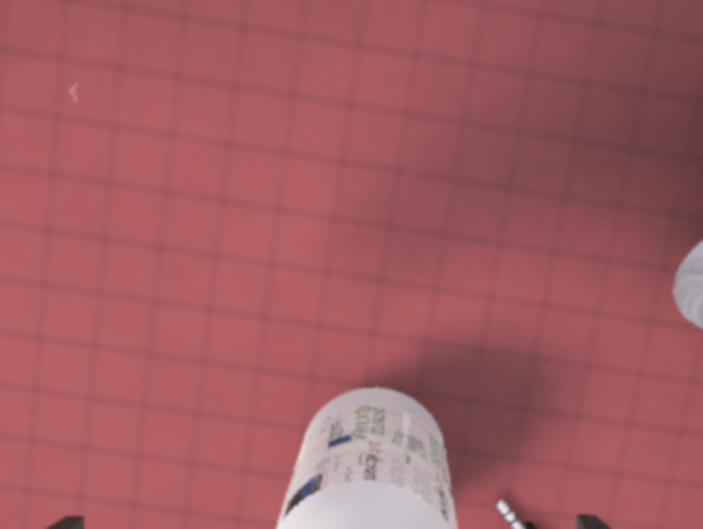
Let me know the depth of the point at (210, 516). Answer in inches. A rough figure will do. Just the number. 10
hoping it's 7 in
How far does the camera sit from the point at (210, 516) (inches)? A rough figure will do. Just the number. 10
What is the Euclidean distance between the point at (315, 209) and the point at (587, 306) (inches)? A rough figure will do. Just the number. 4
